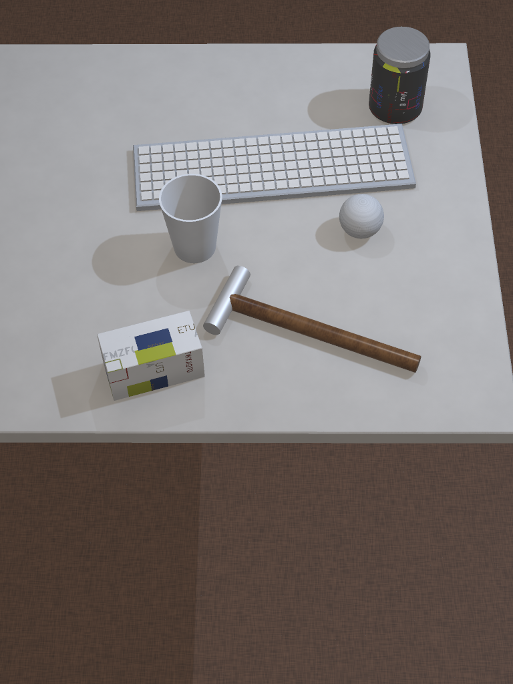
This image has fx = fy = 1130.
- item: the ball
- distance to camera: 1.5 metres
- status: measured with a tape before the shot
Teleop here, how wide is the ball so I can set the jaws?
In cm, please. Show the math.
Distance from the camera = 150.0 cm (as stated)
Edges: (339, 216), (383, 216)
Size in the image = 383 - 339 = 44 px
Actual size = distance from the camera * size in the image / focal length = 150.0 * 44 / 1130 = 5.8 cm
